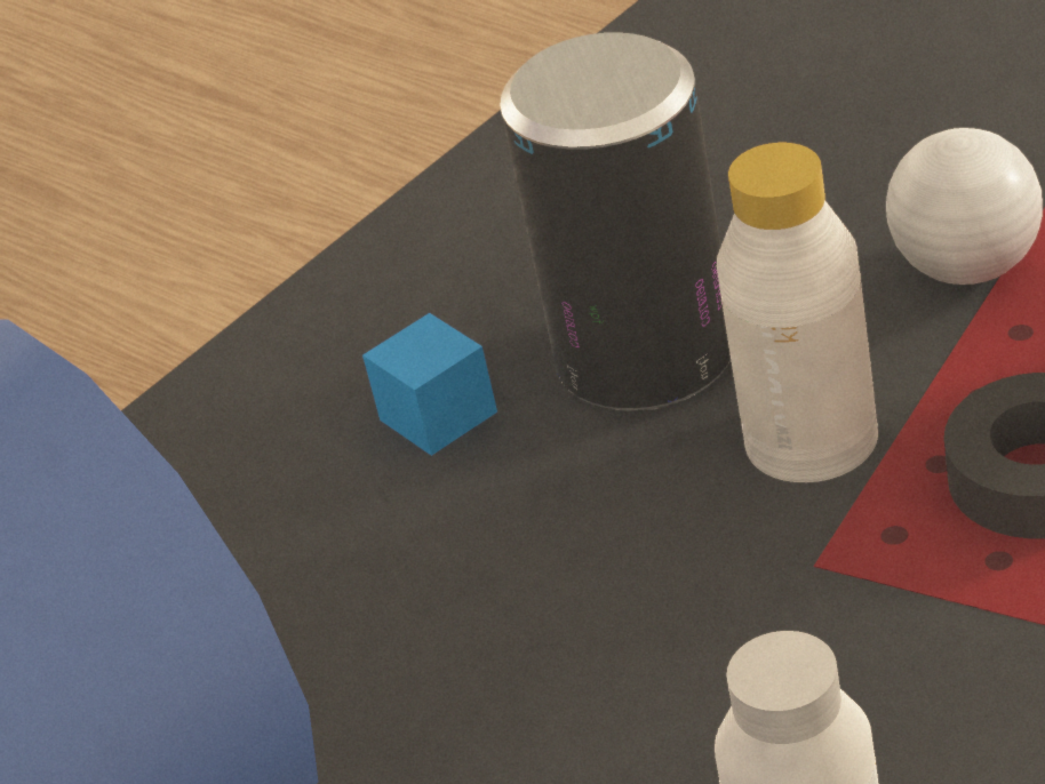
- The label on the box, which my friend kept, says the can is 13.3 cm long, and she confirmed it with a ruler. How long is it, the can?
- 13.3 cm.
